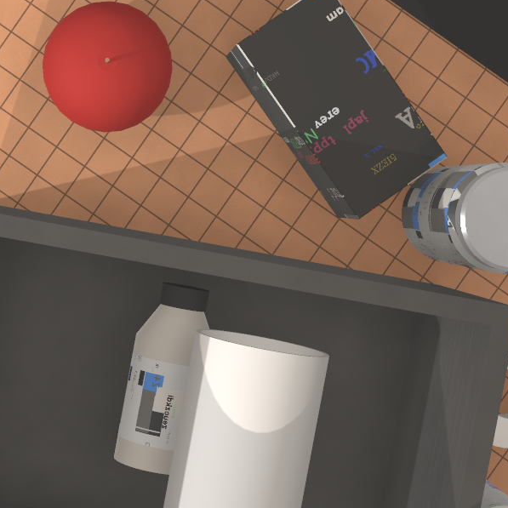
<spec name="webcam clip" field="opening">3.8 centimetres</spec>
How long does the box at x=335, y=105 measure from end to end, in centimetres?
Maybe 12.5 centimetres.

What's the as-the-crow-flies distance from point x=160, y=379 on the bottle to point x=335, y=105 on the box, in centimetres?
Estimated: 19.5 centimetres.

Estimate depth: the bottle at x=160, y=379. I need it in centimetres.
Estimated at 82.8 centimetres.

